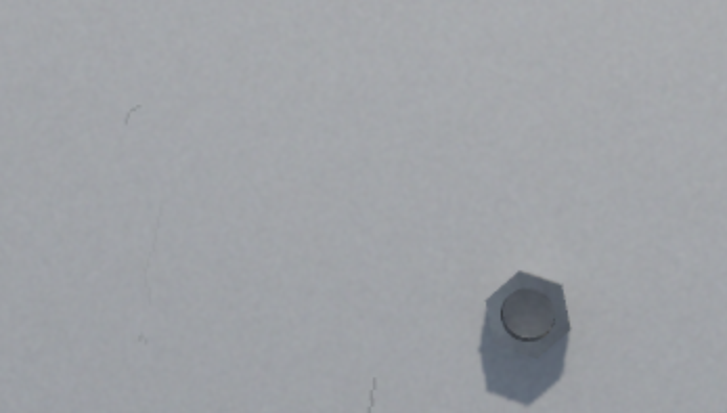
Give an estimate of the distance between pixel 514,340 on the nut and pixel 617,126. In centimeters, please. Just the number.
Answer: 4
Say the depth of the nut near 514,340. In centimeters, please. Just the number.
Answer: 17.3
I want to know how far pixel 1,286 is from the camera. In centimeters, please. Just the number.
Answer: 19.8
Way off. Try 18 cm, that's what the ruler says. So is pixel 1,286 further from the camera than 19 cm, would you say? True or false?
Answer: false
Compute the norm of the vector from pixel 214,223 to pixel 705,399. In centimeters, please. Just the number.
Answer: 8.2
